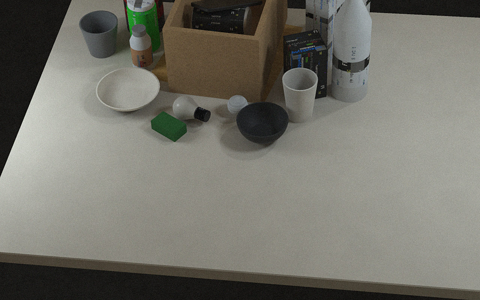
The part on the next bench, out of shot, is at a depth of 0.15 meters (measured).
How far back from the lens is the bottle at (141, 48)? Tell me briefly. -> The distance from the camera to the bottle at (141, 48) is 2.2 meters.
